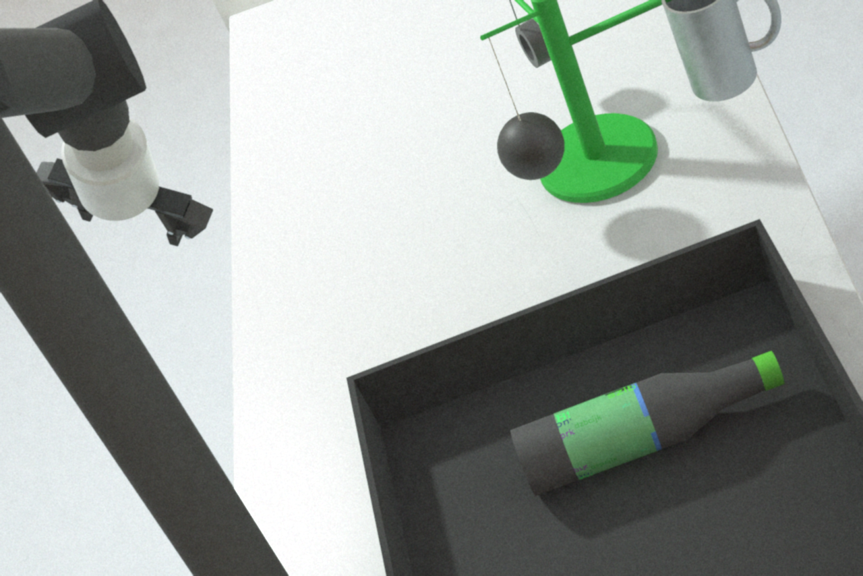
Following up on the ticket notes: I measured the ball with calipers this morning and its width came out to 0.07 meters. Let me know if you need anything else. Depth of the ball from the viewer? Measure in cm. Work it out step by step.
Actual span ≈ 7.0 cm, as given
Opposite edges: (497, 146), (564, 146)
Span in pixels = 564 - 497 = 67 px
Focal length ≈ 1480 px
Depth = focal length · actual span / span in pixels = 1480 · 7.0 / 67 = 154.6 cm
